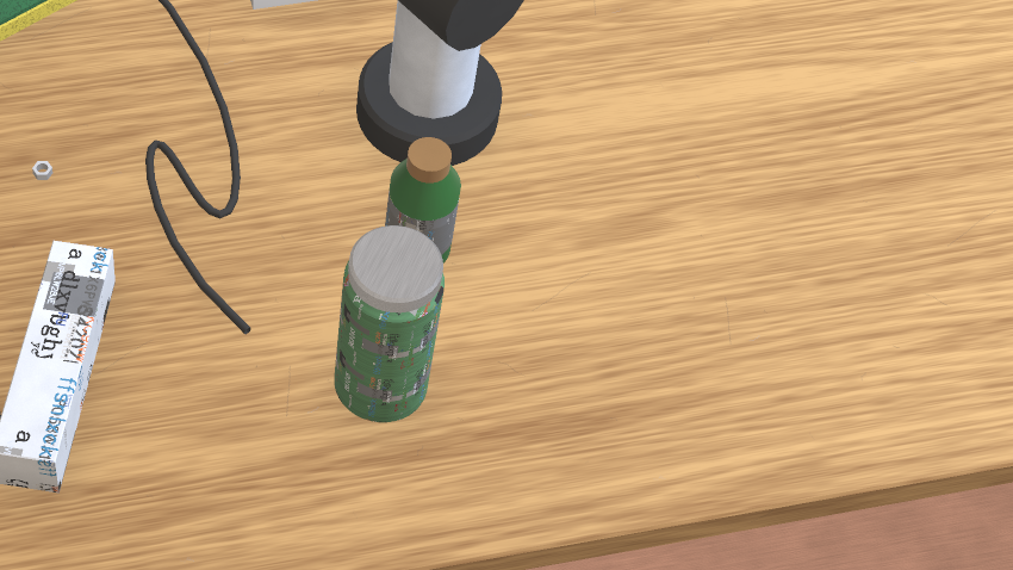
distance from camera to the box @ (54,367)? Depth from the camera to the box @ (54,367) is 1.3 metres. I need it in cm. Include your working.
Distance ≈ 130.0 cm (given)
There's nothing to calculate: the depth is 130.0 cm.
